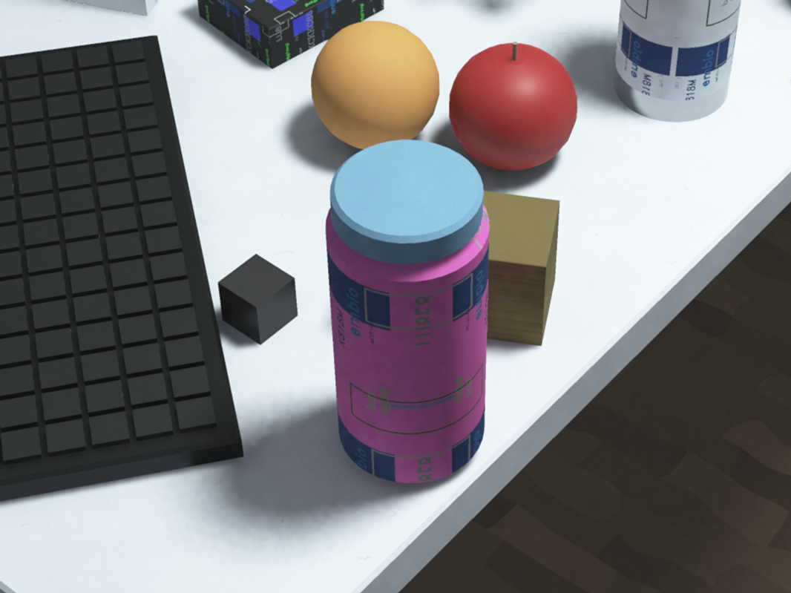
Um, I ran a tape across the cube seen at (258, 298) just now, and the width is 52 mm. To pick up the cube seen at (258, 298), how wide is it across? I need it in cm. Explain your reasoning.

Actual span ~ 5.2 cm (as stated)
There's nothing to calculate: the width is 5.2 cm.
